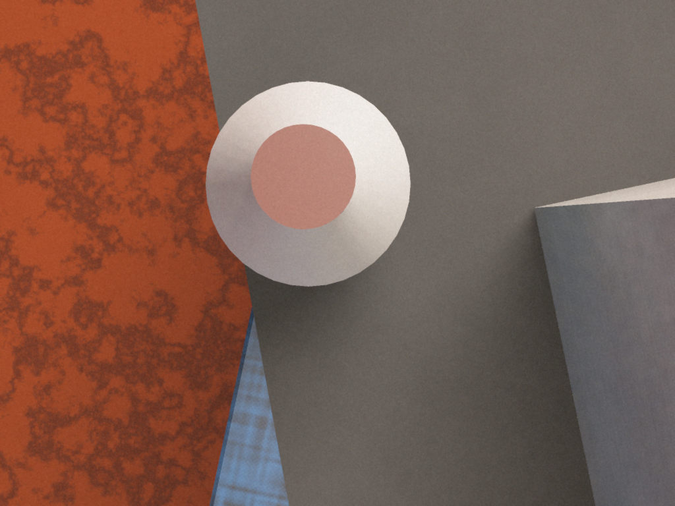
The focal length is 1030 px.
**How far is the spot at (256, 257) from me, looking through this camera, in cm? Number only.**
34.2

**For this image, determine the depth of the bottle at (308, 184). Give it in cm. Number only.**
29.3

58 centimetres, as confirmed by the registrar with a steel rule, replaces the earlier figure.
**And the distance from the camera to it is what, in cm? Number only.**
58

